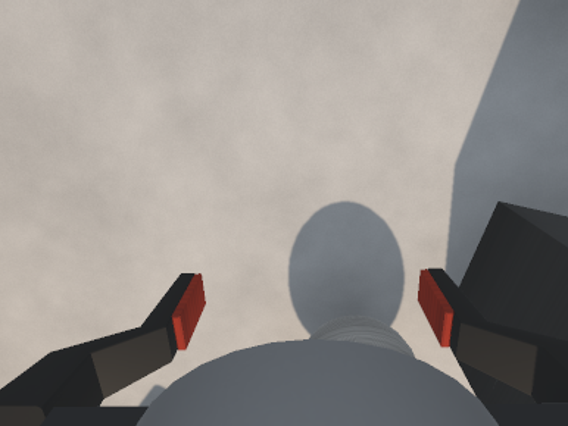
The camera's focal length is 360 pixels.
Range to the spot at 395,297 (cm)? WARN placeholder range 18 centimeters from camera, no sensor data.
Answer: Relative to the camera, the spot at 395,297 sits at a depth of 21.4 centimeters.
